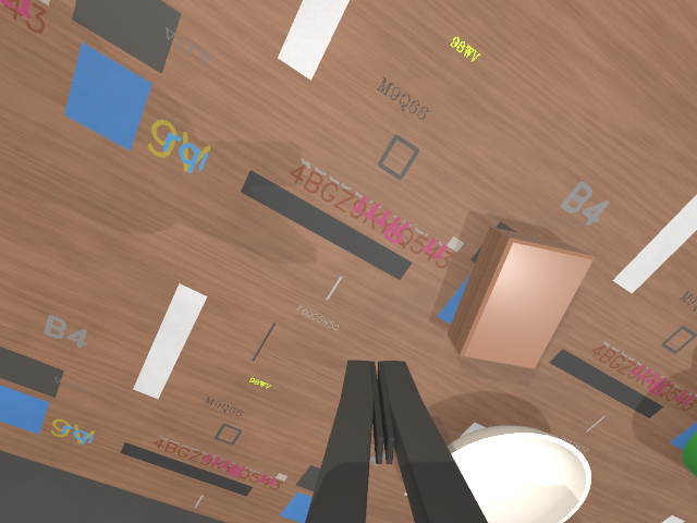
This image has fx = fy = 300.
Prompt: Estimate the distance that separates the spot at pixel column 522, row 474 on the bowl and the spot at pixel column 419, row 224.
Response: approx 193mm

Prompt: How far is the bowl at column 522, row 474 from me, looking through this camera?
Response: Maybe 207mm.

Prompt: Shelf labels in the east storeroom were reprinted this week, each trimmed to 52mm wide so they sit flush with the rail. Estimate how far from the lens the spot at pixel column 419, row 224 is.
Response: About 148mm from the camera.

